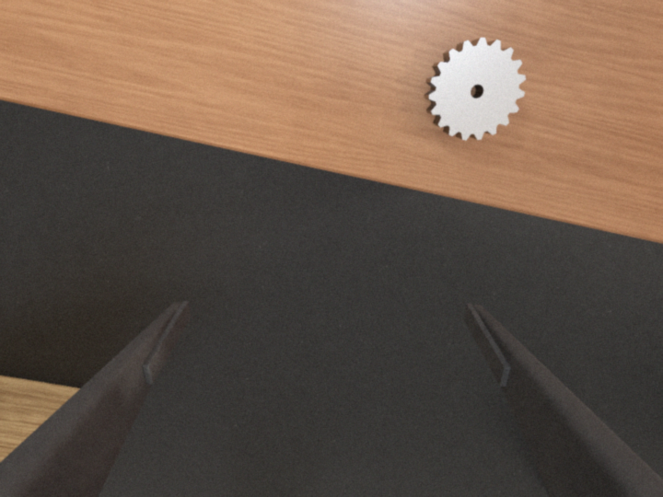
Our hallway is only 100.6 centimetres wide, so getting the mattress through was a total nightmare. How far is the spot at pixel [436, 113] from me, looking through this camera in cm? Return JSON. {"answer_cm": 21.4}
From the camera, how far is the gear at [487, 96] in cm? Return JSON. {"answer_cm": 21.1}
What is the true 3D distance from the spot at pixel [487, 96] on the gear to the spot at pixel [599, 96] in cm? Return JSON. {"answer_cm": 6.9}
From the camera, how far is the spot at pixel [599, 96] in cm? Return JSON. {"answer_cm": 22.3}
